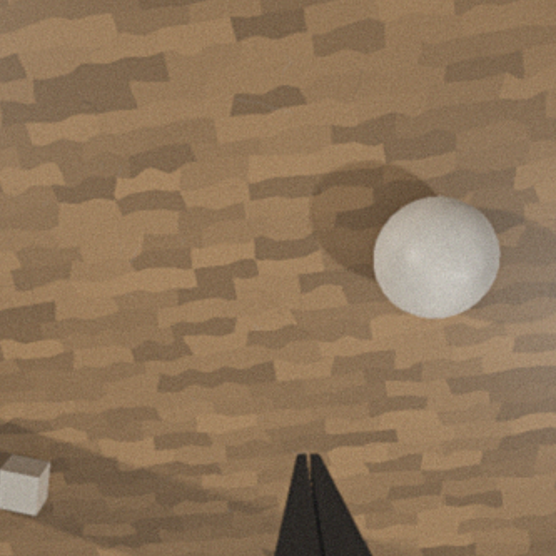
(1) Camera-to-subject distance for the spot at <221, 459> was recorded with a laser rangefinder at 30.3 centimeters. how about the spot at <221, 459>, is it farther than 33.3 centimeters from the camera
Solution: No
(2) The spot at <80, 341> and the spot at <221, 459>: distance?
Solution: Around 10.3 centimeters
